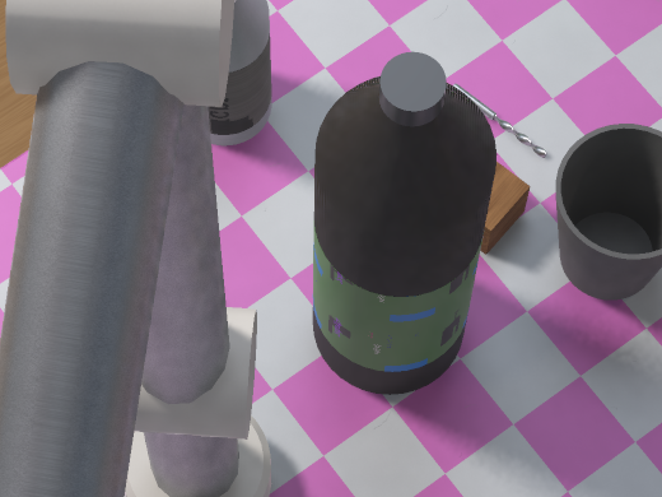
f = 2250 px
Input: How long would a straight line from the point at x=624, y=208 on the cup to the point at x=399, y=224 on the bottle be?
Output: 28.9 cm
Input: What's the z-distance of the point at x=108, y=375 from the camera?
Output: 72.6 cm
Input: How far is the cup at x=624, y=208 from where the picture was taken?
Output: 132.1 cm
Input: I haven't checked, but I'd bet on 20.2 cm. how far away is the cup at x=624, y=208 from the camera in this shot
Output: 132.1 cm
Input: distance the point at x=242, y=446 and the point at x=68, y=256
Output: 52.9 cm
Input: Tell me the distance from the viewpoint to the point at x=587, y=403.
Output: 128.7 cm
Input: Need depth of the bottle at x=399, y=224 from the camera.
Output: 106.8 cm
